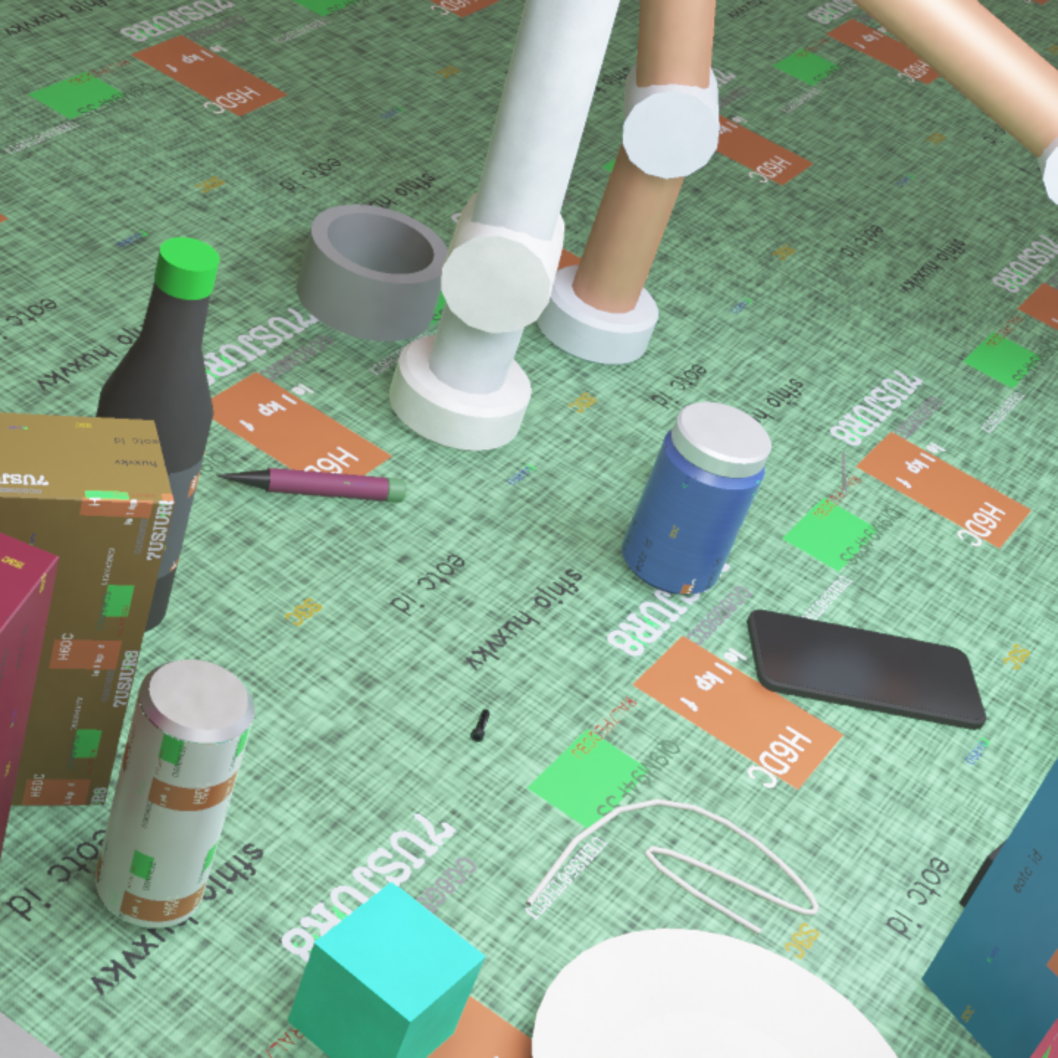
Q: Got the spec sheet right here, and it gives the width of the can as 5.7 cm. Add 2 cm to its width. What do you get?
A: 7.7 cm
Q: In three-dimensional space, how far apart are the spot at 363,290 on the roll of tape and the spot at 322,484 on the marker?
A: 21.2 cm
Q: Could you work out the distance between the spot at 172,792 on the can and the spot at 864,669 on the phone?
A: 56.9 cm
